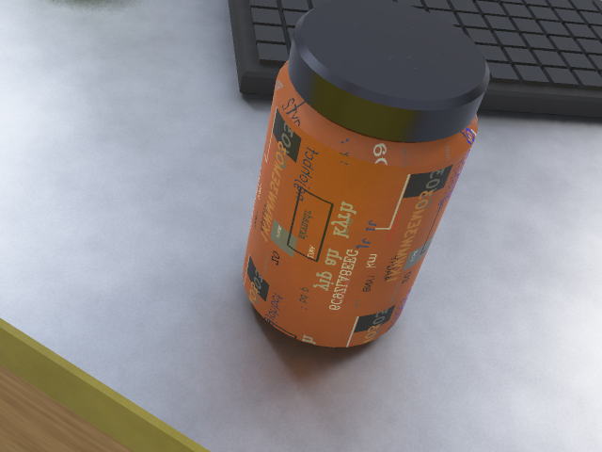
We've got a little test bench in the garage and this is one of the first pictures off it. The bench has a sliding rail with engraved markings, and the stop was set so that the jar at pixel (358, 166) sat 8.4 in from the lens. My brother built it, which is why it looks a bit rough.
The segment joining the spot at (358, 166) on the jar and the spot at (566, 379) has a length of 5.5 in.
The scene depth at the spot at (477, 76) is 8.5 in.
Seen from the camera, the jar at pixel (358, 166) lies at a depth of 8.4 in.
